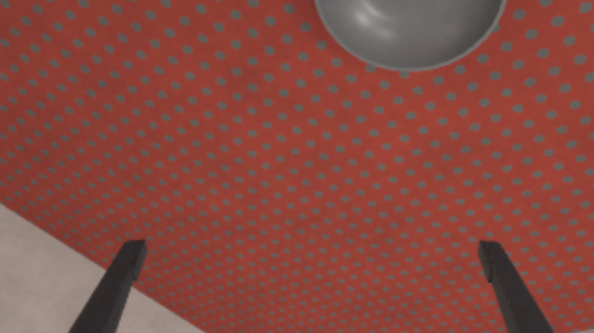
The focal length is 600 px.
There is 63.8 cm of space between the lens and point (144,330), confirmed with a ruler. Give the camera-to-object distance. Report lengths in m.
0.638 m.
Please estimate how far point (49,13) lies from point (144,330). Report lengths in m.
Approx. 0.361 m.
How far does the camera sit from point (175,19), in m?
Approx. 0.385 m.
